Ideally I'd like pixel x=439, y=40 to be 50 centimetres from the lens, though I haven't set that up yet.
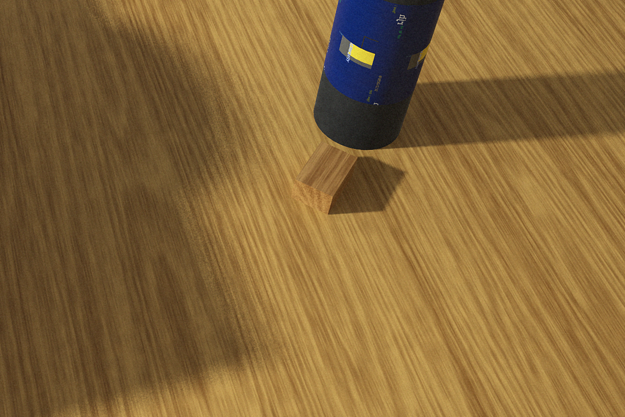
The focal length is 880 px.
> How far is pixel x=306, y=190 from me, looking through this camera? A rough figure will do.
Roughly 53 centimetres.
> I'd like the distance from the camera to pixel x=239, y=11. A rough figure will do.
Roughly 65 centimetres.
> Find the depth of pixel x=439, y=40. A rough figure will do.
Roughly 67 centimetres.
